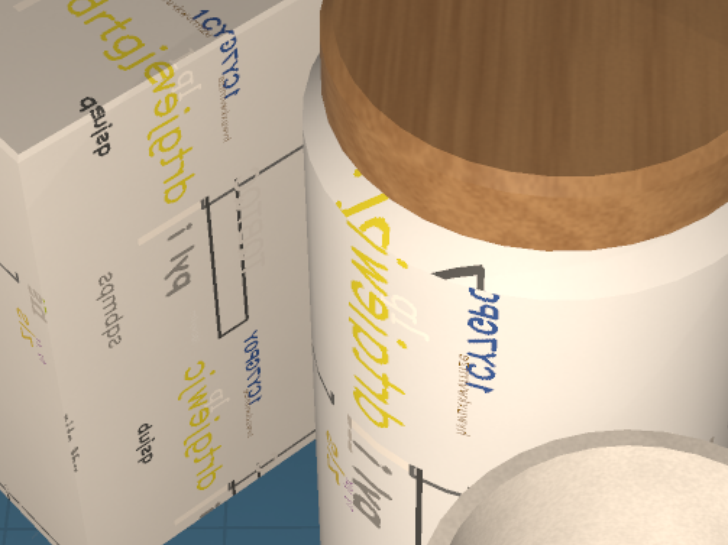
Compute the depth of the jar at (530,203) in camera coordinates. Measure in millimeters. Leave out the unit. 310
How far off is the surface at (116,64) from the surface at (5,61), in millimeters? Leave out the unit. 18
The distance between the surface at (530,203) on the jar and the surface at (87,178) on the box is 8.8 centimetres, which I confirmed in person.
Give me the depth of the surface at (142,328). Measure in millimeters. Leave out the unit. 402
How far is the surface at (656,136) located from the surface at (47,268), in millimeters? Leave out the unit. 111
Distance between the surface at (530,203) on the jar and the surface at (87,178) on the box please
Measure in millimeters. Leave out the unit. 88
